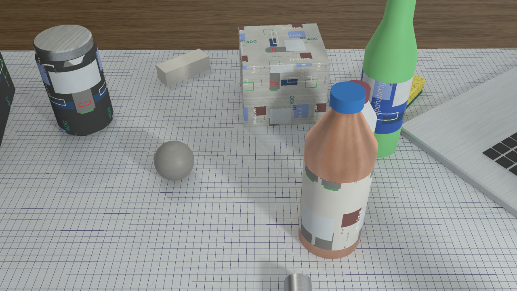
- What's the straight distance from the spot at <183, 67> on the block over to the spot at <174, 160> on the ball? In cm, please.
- 23.2 centimeters
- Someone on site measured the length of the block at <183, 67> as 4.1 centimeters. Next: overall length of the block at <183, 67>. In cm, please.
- 4.1 centimeters
